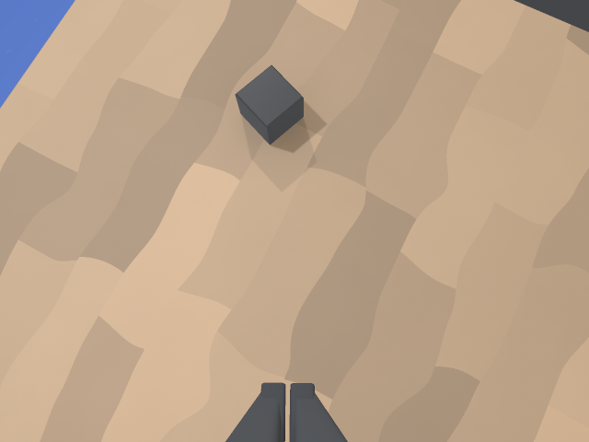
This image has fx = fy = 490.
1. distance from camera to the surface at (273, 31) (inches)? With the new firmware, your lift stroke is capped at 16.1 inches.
Seen from the camera, the surface at (273, 31) lies at a depth of 13.9 inches.
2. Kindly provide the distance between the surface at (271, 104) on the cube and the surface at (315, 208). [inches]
From the surface at (271, 104) on the cube to the surface at (315, 208) it is 2.8 inches.
